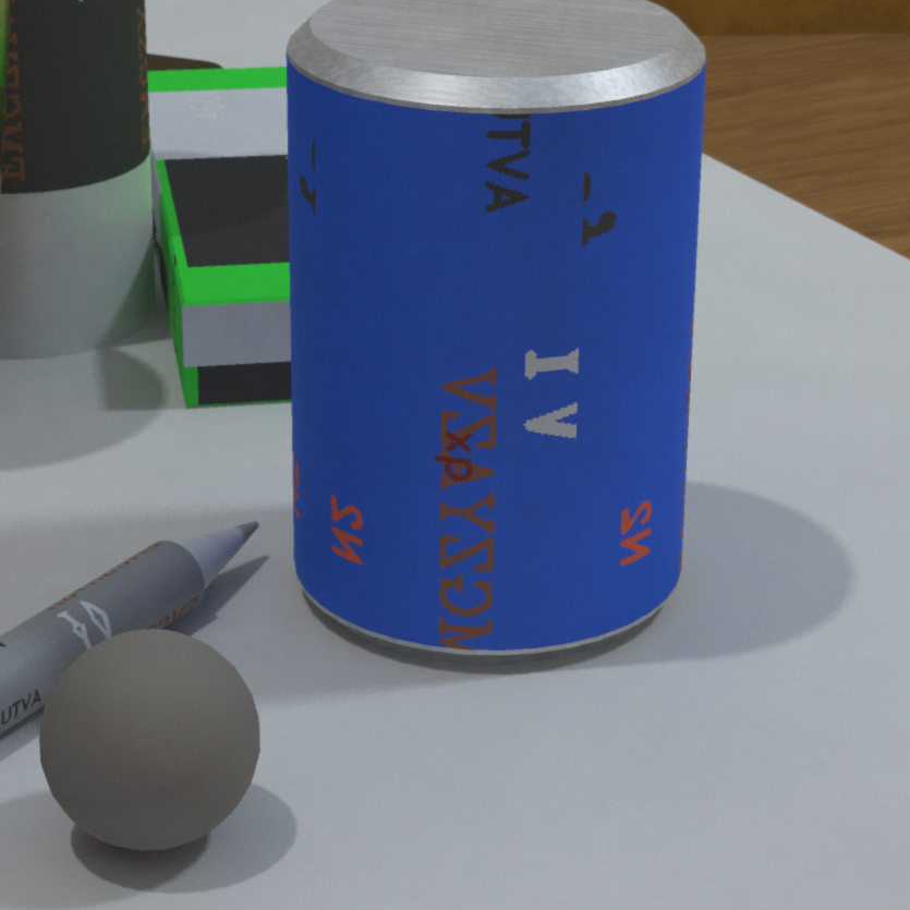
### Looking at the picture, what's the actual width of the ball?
The ball: about 34 mm.

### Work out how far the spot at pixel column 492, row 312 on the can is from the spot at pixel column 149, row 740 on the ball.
Just about 95 mm.

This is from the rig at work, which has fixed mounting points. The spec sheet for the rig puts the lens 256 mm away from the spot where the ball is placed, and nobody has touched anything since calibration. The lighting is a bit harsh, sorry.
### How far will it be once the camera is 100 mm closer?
It works out to 156 mm.

